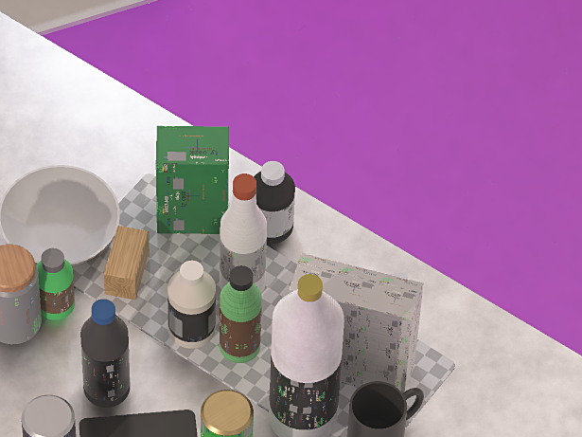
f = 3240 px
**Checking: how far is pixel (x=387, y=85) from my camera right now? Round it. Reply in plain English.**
Measured from the camera, pixel (x=387, y=85) is 5.3 m away.

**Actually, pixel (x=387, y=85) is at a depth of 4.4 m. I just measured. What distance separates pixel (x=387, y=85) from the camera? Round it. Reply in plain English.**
The range from the camera to pixel (x=387, y=85) is 4.4 m.

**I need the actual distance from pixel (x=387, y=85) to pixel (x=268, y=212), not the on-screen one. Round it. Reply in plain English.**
Measured point to point, pixel (x=387, y=85) and pixel (x=268, y=212) are 0.9 m apart.

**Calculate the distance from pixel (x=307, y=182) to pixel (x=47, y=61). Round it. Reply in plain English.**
Measured point to point, pixel (x=307, y=182) and pixel (x=47, y=61) are 0.7 m apart.

